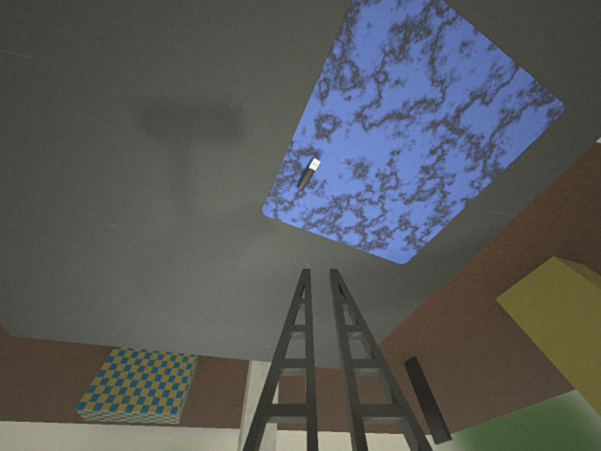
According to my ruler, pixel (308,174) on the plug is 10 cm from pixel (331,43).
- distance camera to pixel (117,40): 16 cm
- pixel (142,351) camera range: 145 cm
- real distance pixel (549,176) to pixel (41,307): 70 cm
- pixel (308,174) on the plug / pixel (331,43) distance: 10 cm
